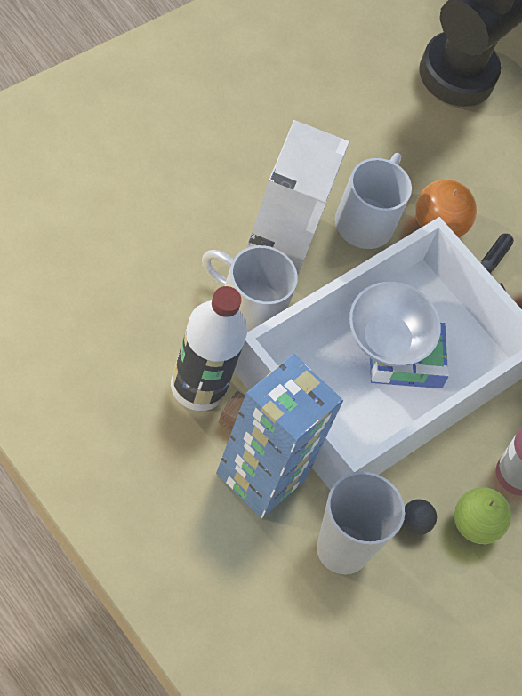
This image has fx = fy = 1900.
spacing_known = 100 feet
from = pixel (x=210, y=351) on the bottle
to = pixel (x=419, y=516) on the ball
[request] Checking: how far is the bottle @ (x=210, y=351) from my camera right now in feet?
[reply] 7 feet
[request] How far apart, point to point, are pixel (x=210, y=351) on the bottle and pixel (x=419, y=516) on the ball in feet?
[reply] About 1 foot, going by the photo. Is 100 feet a typo?
